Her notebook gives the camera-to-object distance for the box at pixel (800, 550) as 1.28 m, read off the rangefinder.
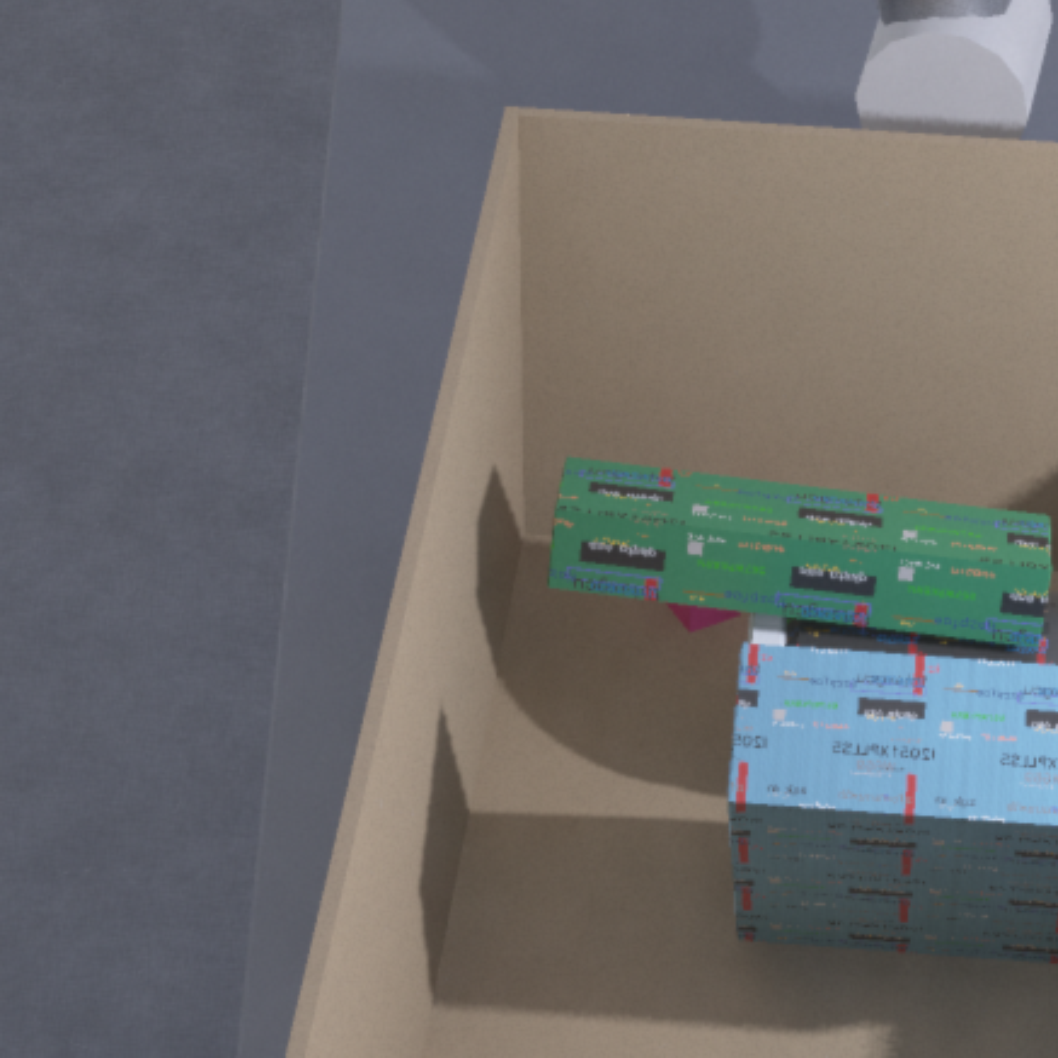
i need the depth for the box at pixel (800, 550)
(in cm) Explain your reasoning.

Distance = 128.0 cm (your figure)
No estimate is needed, so the answer is 128.0 cm.
